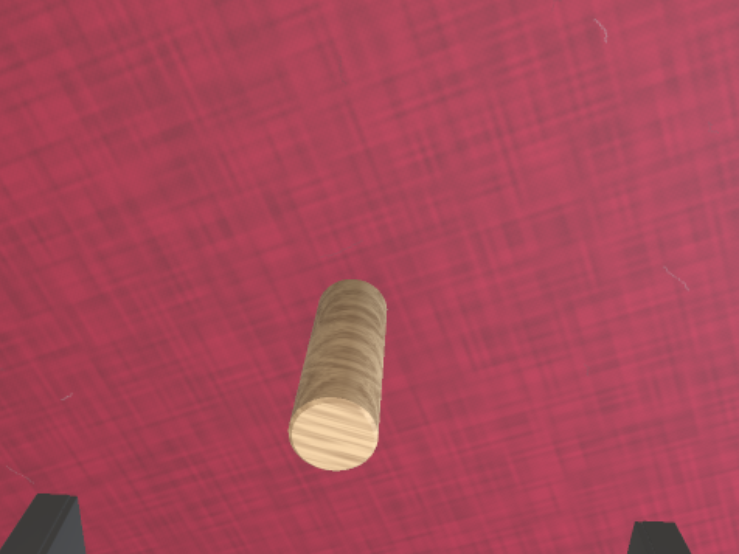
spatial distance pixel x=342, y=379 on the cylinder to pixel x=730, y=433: 15.2 centimetres
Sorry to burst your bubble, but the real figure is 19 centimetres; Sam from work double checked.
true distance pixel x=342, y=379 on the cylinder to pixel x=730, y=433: 19 centimetres
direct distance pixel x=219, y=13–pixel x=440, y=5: 7.6 centimetres
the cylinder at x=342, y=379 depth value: 24.6 centimetres
